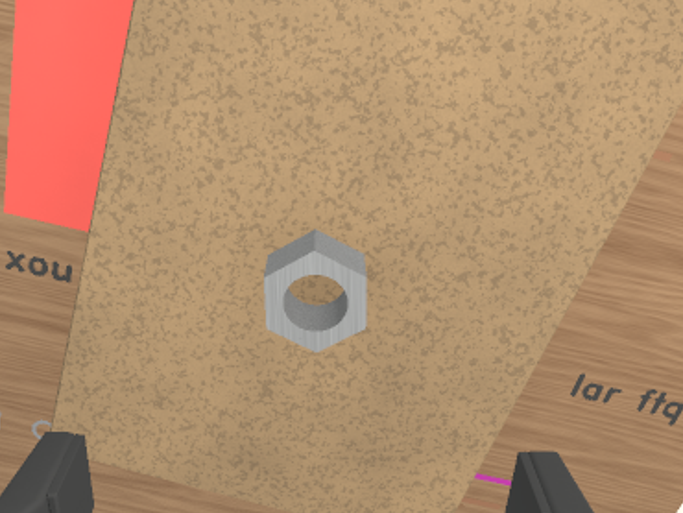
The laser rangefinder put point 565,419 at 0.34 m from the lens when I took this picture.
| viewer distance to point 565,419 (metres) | 0.34 |
